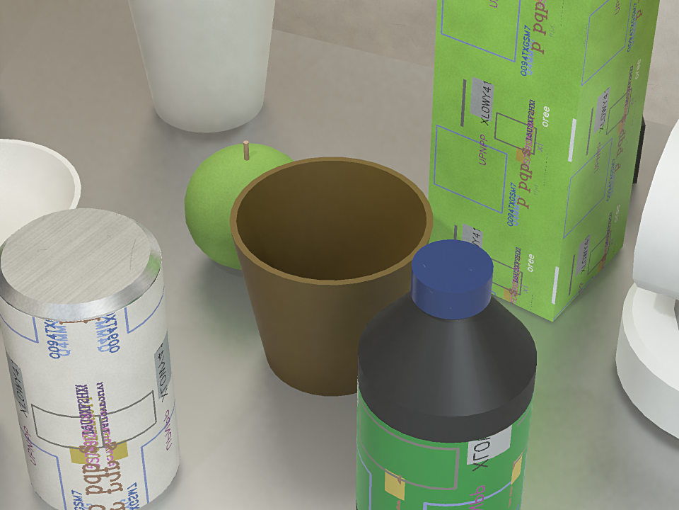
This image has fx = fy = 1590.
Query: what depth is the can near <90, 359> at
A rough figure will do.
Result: 61 centimetres
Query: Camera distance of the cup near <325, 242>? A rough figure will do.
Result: 76 centimetres
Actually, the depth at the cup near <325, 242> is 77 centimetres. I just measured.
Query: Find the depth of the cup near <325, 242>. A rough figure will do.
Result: 77 centimetres
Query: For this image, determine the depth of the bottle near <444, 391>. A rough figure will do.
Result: 59 centimetres
